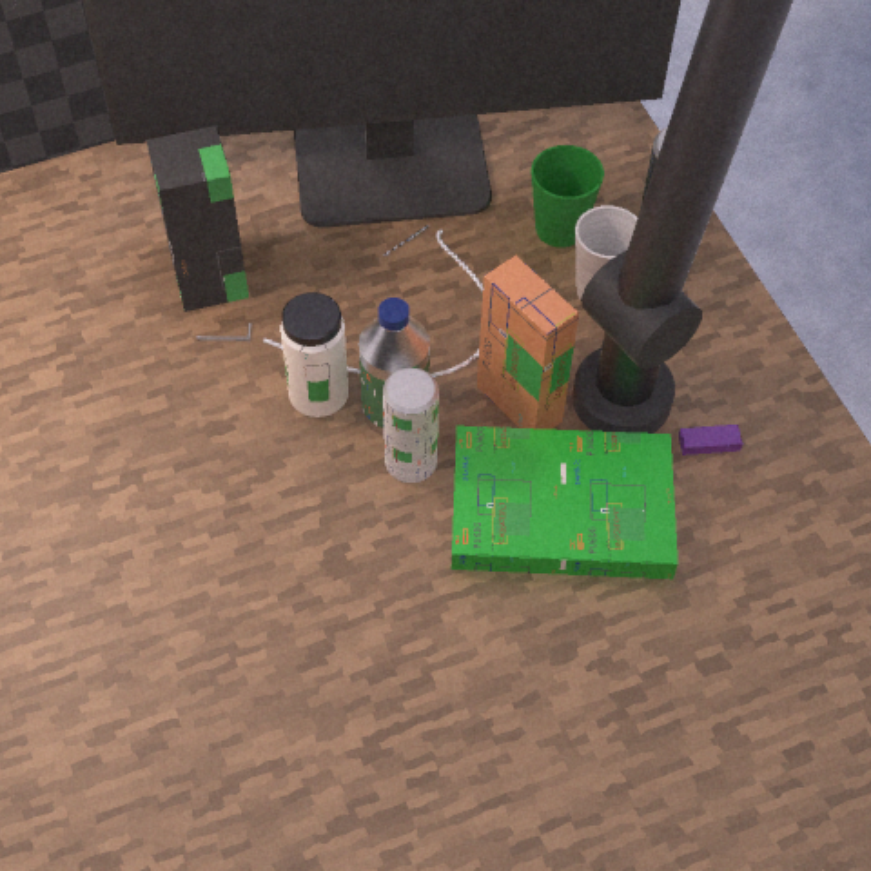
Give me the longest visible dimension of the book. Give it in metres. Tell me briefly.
Maybe 0.21 m.
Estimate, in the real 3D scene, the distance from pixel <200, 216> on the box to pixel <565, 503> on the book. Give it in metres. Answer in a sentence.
It comes to 0.47 m.
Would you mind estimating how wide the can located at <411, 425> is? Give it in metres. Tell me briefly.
Looks like 0.05 m.
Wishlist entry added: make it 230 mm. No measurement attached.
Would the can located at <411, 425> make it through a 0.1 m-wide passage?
Yep
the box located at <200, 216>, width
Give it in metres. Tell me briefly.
Around 0.07 m, I'd say.
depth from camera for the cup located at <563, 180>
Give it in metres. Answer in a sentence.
That's 1.64 m.
